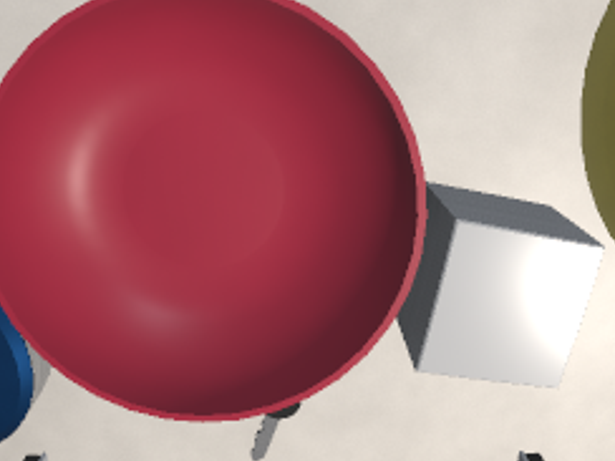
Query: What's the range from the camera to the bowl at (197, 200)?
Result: ~0.26 m
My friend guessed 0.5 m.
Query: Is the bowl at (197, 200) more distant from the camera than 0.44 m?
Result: no
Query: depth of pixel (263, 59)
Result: ~0.24 m
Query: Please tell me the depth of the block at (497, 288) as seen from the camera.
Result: ~0.22 m
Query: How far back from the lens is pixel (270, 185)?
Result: ~0.26 m
